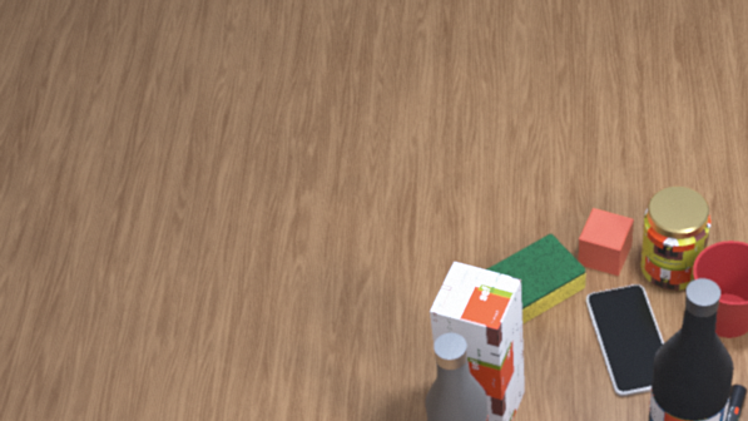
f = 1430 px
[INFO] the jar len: 0.12 m.
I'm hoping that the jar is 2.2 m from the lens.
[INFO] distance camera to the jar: 1.57 m.
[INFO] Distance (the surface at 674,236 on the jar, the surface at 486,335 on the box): 0.29 m.
